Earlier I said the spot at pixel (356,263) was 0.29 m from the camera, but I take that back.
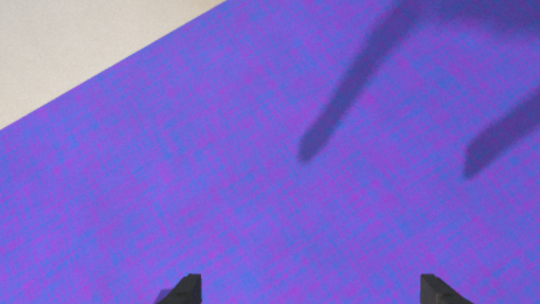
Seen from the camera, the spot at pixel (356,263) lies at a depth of 0.21 m.
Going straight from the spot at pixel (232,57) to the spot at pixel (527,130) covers 0.2 m.
